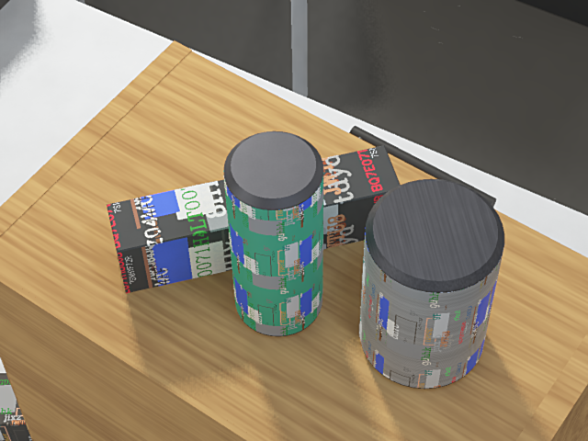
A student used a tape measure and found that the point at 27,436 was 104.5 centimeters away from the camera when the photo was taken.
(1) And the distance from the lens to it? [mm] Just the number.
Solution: 1045
